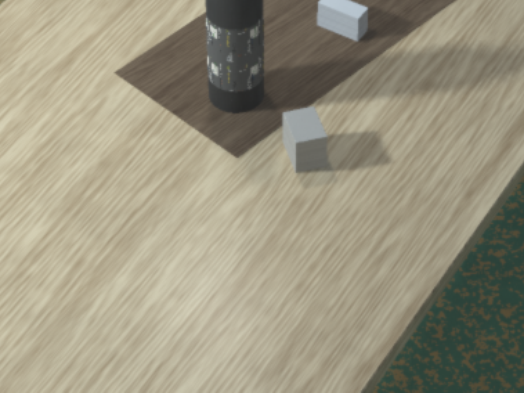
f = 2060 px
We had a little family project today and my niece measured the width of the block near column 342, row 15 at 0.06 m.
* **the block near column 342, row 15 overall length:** 0.09 m
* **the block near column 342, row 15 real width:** 0.06 m
